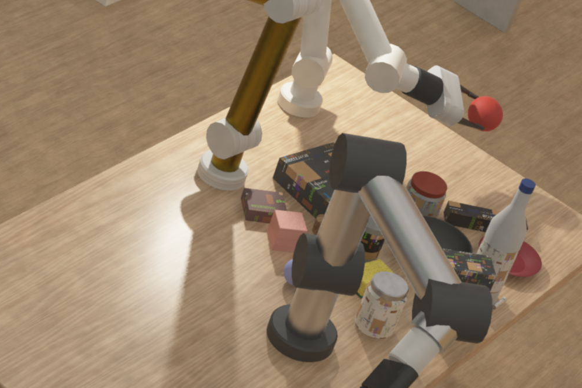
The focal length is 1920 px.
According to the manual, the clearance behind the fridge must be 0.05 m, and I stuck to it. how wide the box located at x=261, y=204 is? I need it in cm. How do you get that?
Distance from the camera ≈ 400.2 cm
Opposite edges: (241, 203), (286, 209)
Apparent size = √((286 − 241)² + (209 − 203)²) = 45 px
True size = distance from the camera × apparent size / focal length = 400.2 × 45 / 1920 = 9.4 cm
